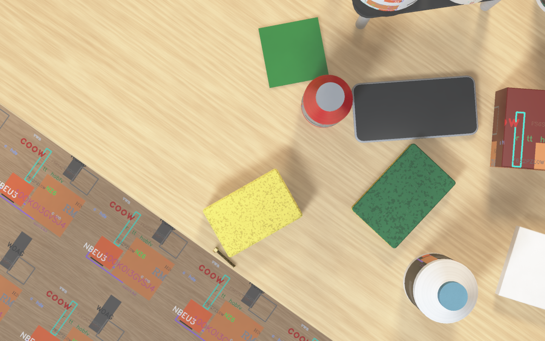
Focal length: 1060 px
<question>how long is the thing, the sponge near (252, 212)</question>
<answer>9.8 cm</answer>
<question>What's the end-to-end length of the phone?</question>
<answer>14.7 cm</answer>
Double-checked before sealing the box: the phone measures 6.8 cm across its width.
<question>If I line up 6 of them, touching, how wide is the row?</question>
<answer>40.8 cm</answer>
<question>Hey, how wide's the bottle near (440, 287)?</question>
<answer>6.6 cm</answer>
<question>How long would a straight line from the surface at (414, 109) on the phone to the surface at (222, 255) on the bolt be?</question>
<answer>27.8 cm</answer>
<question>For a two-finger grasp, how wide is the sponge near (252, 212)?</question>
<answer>6.2 cm</answer>
